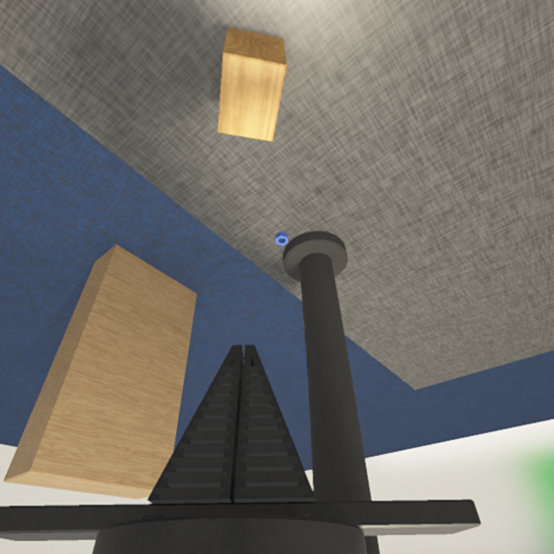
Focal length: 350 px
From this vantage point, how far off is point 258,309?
193 centimetres
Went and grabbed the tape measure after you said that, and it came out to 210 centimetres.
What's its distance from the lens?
210 centimetres
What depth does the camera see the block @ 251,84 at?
29 centimetres
